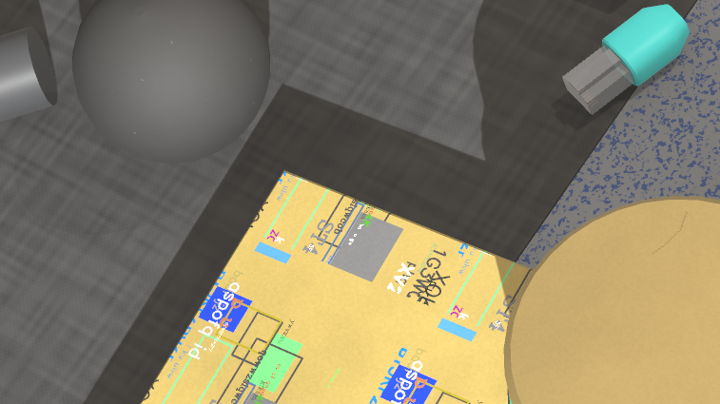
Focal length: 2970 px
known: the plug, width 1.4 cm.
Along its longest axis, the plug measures 3.2 cm.
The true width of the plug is 1.4 cm.
